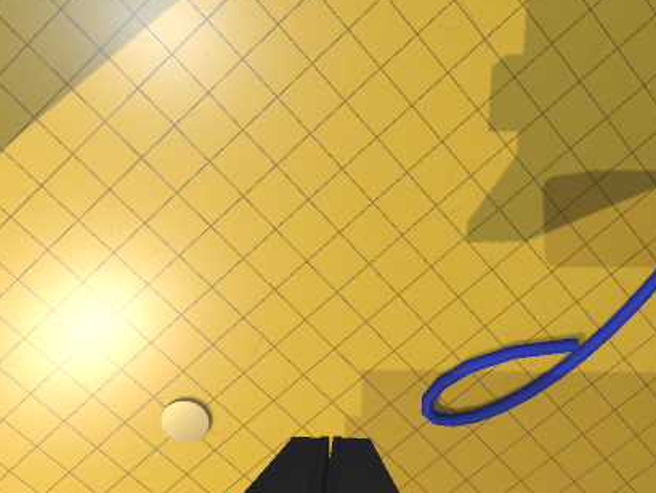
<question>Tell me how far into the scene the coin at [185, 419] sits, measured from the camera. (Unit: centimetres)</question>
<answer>21.6 cm.</answer>
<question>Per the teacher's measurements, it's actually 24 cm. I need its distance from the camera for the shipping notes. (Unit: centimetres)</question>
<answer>24 cm.</answer>
